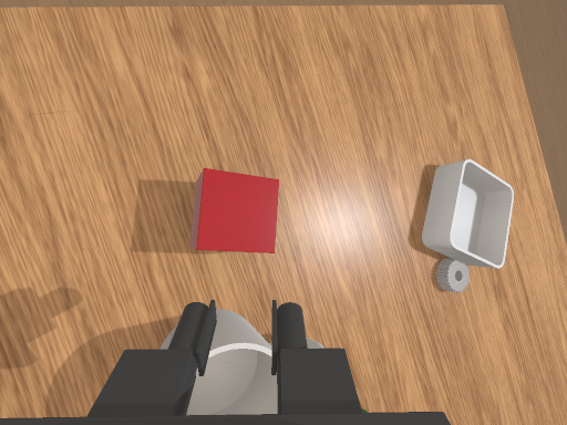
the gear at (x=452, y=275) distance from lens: 12.2 inches.
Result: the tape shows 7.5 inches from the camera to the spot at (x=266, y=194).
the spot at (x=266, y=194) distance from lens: 7.5 inches.
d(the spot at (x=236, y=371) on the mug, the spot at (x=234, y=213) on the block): 5.2 inches.
